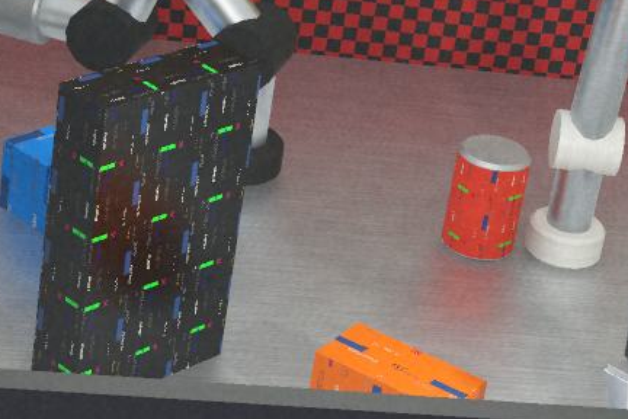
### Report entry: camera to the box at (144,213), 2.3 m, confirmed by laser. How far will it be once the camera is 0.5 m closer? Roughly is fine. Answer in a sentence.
It works out to 1.8 m.

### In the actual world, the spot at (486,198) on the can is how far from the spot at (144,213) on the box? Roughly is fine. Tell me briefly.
0.6 m

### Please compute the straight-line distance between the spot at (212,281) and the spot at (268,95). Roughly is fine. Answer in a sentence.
It comes to 0.5 m.

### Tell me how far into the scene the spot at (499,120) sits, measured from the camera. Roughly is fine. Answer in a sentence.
It's 3.1 m away.

